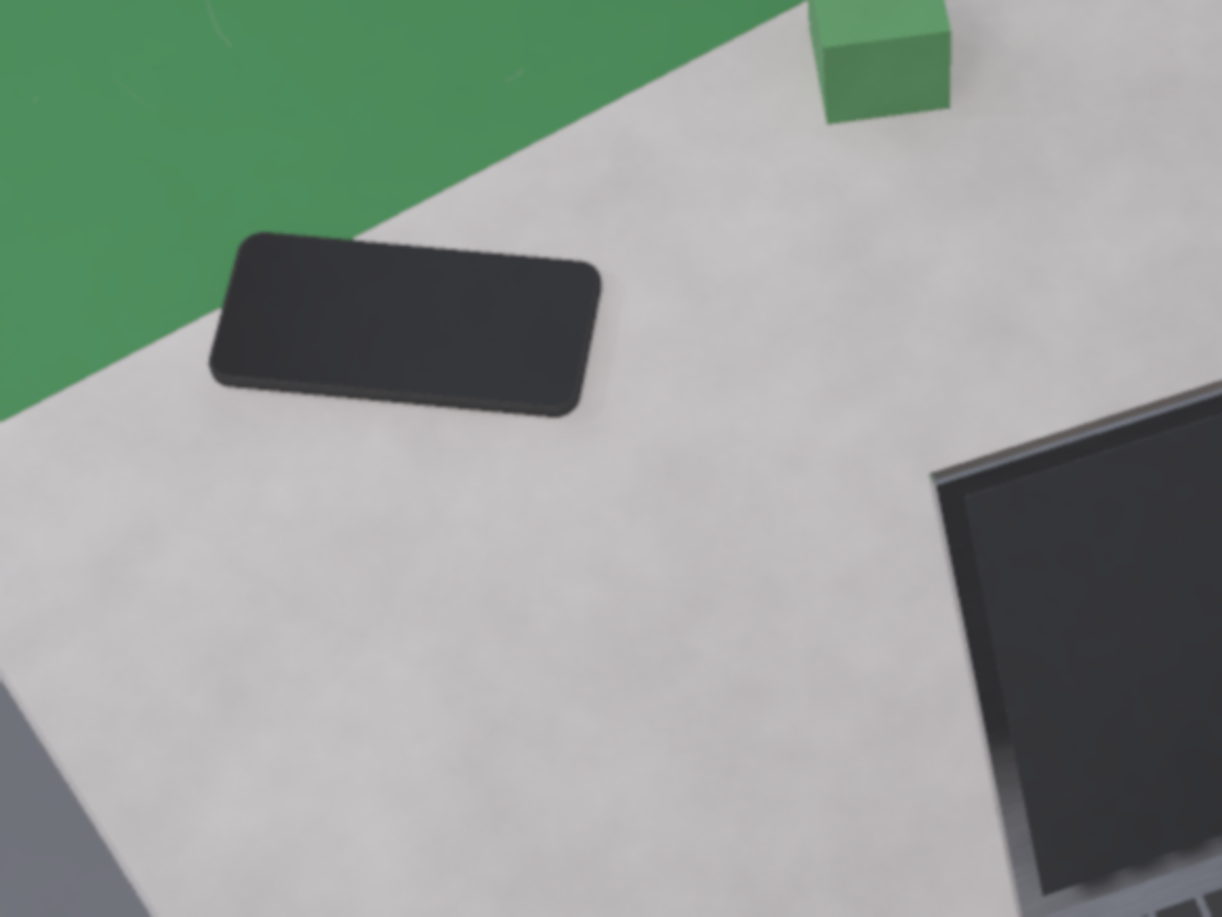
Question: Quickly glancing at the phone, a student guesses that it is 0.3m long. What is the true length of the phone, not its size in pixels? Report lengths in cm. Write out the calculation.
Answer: Distance ≈ 130.6 cm
Edge pixels: (224, 306), (592, 341)
Apparent size = sqrt((592 - 224)^2 + (341 - 306)^2) = 370 px
Focal length ≈ 3170 px
Actual size = distance * apparent size / focal length = 130.6 * 370 / 3170 = 15.2 cm
